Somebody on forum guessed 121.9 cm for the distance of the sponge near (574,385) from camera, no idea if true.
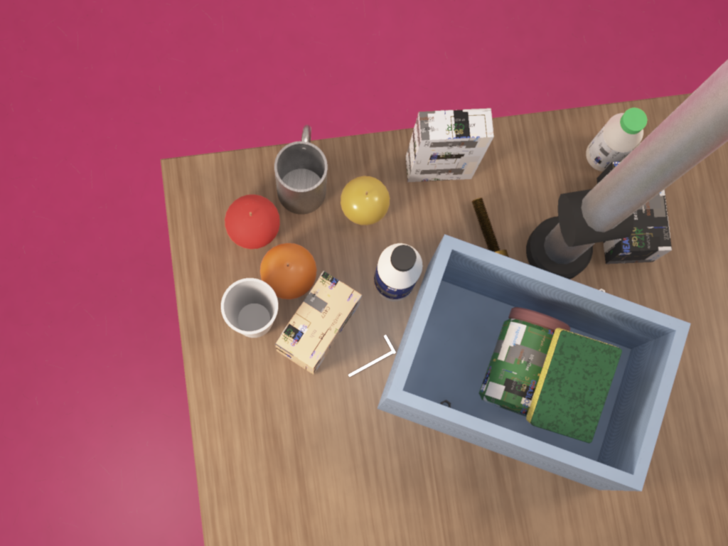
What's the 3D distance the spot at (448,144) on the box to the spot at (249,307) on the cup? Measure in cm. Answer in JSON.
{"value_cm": 33.2}
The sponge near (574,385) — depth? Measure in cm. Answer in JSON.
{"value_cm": 114.5}
